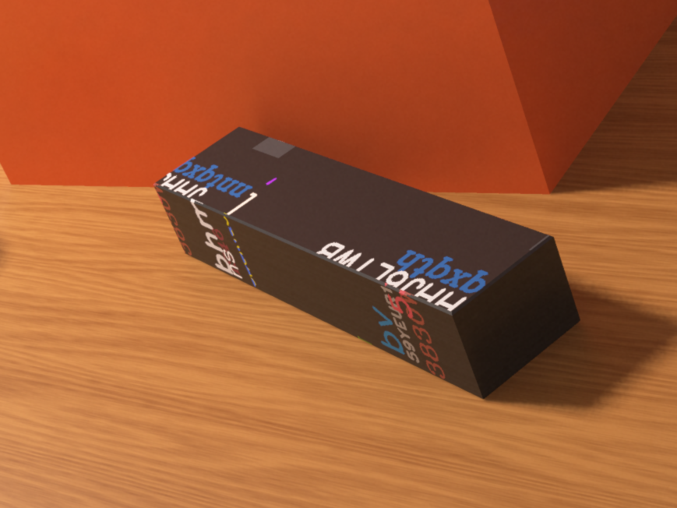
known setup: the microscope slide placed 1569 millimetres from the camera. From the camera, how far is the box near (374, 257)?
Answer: That's 552 millimetres.
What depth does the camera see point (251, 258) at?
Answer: Depth: 618 millimetres.
